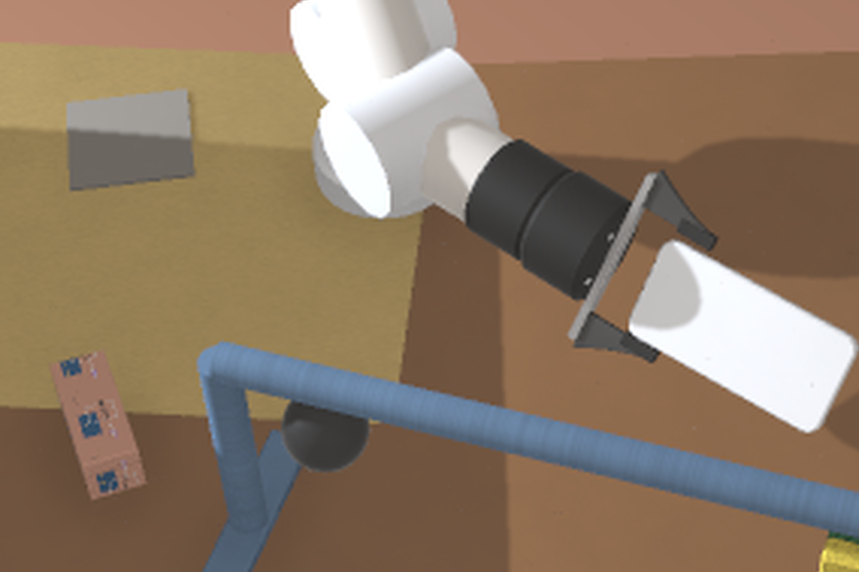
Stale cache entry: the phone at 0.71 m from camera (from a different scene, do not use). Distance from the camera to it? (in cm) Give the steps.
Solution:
True size ≈ 14.5 cm
Edge pixels: (645, 283), (839, 389)
Size in the image = √((839 − 645)² + (389 − 283)²) = 221 px
Focal length ≈ 2260 px
Distance = focal length × true size / size in the image = 2260 × 14.5 / 221 = 148.3 cm
